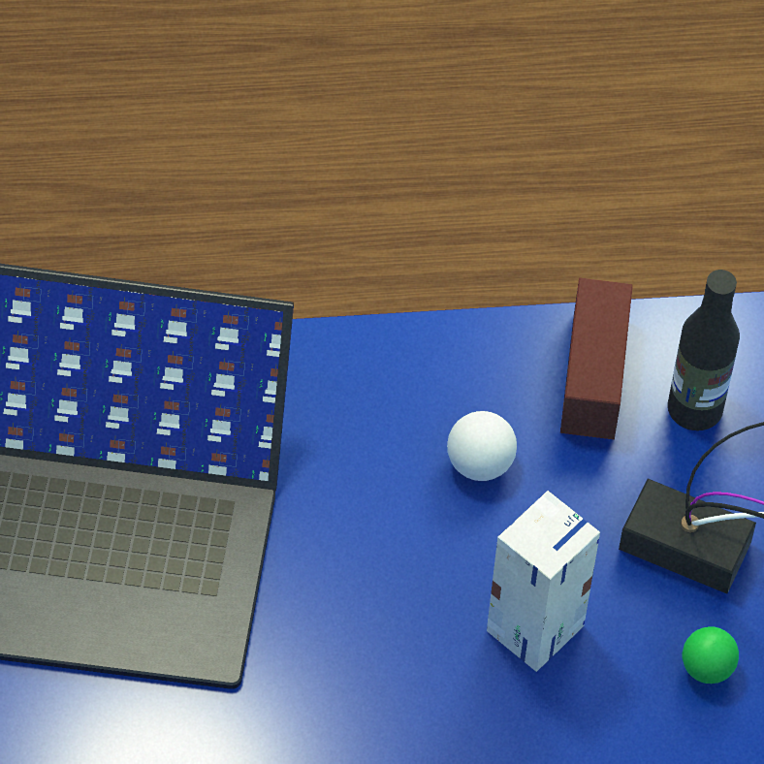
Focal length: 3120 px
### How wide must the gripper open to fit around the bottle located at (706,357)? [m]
0.06

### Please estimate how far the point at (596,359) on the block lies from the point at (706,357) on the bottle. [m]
0.13

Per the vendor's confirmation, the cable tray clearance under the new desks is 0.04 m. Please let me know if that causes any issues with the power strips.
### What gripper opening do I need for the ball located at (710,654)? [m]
0.05

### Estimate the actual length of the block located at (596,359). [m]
0.17

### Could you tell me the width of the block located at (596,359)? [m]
0.06

